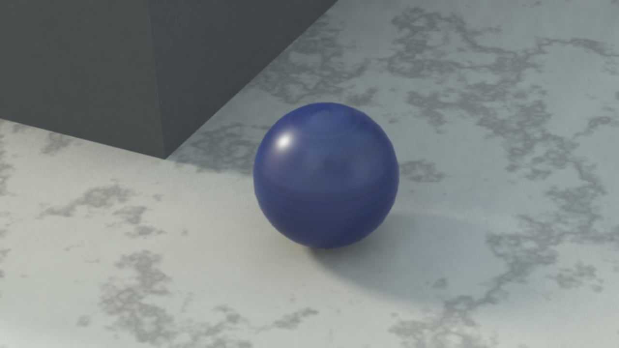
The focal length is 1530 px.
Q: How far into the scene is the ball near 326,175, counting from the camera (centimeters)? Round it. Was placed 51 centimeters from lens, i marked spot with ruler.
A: 51
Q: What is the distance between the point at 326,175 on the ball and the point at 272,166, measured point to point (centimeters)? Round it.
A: 2
